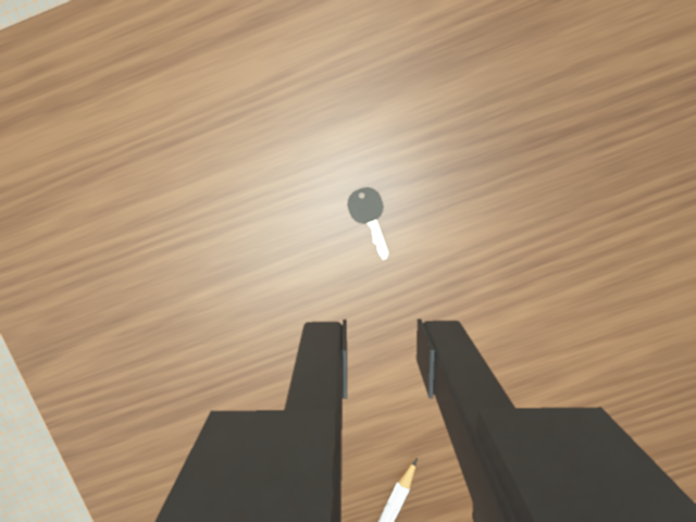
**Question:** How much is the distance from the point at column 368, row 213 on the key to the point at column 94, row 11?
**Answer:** ~22.8 centimeters.

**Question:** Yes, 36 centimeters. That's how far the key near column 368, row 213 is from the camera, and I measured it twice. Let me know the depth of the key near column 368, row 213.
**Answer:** 36 centimeters.

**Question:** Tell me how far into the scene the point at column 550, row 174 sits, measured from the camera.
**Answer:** ~35.7 centimeters.

